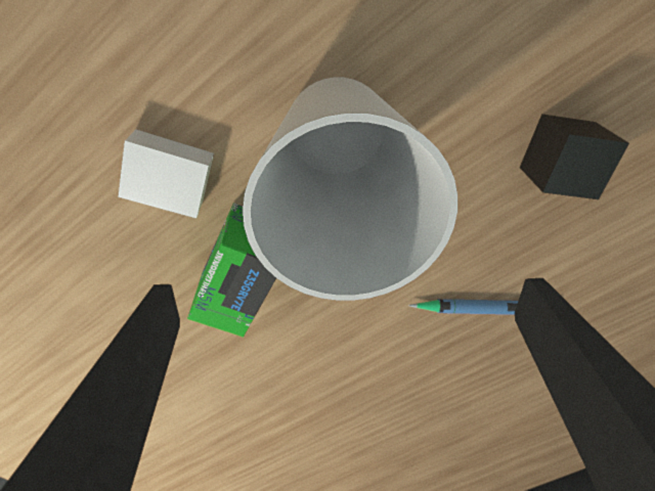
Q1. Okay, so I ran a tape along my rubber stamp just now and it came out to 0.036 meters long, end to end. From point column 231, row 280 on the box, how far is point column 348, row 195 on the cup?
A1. 0.086 meters

